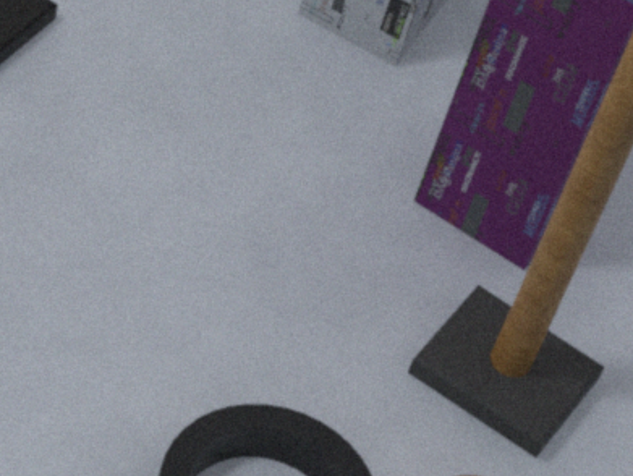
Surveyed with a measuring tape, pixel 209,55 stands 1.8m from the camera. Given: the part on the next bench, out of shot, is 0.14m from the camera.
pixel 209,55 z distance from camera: 1.8m
